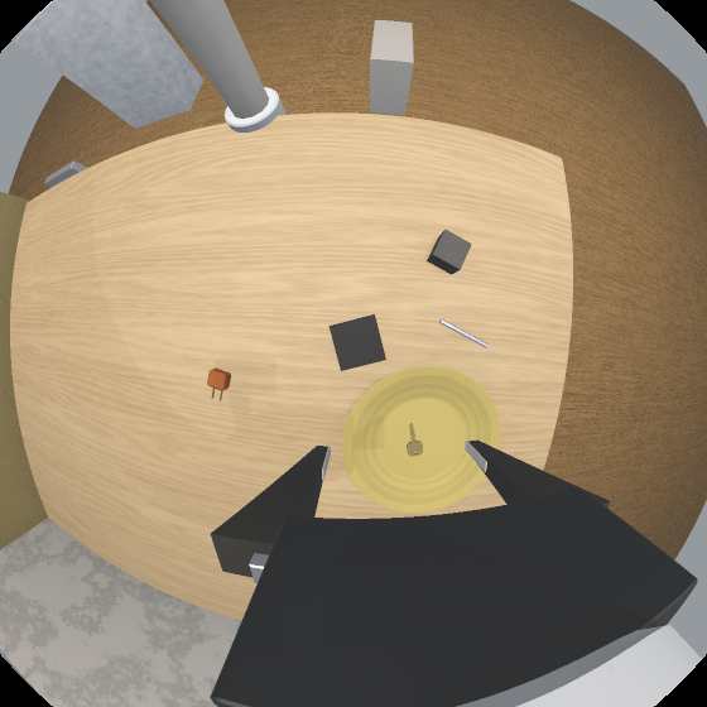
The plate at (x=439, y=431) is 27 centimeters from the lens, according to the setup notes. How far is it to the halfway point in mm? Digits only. 135
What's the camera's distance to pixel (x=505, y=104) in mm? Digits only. 790
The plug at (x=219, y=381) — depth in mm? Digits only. 262
